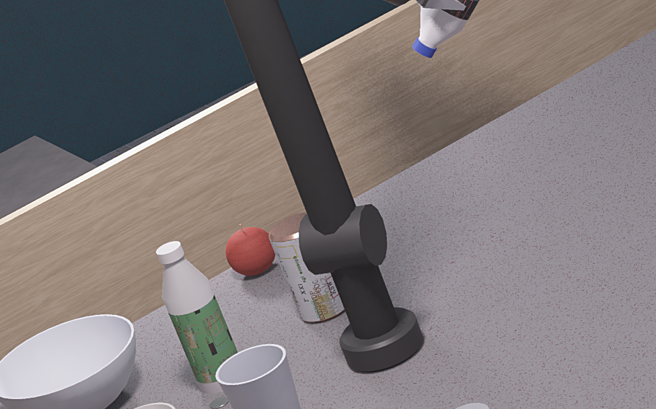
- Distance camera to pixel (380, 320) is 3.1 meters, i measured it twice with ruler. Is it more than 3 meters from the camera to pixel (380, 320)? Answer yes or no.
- yes
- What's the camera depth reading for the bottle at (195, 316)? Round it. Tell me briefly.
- Depth: 3.2 meters.
